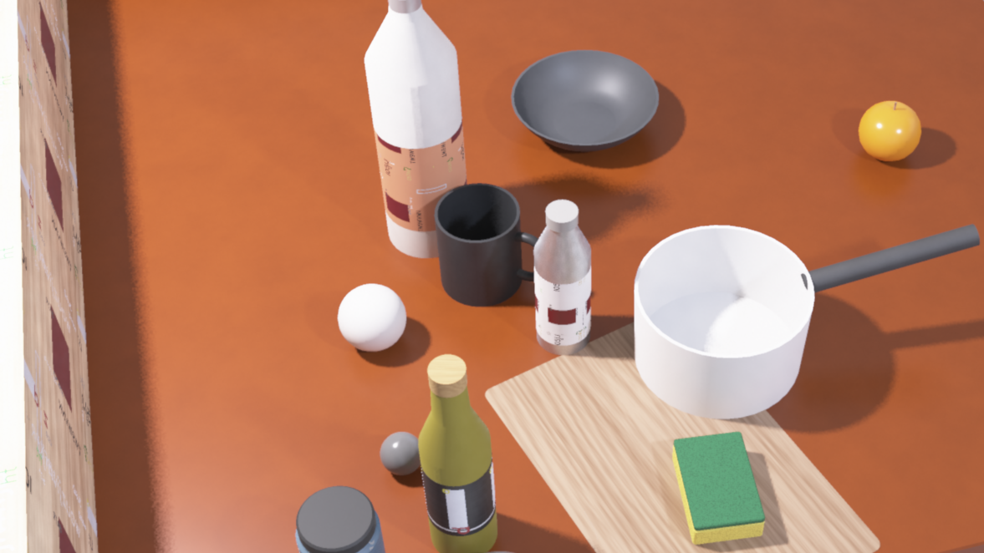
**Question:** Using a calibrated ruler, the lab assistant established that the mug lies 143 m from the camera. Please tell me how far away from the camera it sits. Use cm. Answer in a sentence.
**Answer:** That 143 m doesn't fit this picture. I'd estimate 143 centimeters.

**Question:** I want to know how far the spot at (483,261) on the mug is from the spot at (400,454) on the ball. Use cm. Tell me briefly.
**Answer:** Looks like 22 centimeters.

